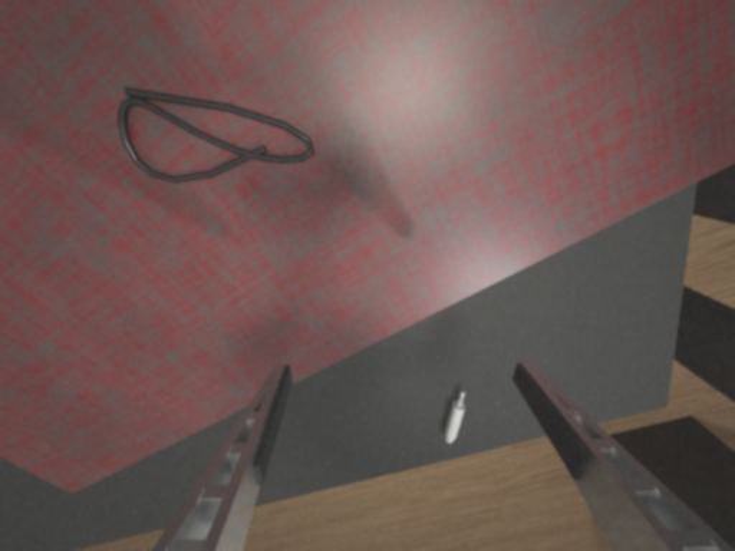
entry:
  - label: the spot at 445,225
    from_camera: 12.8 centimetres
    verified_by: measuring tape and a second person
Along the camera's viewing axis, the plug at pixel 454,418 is 17.4 centimetres out.
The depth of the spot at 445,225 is 12.8 centimetres.
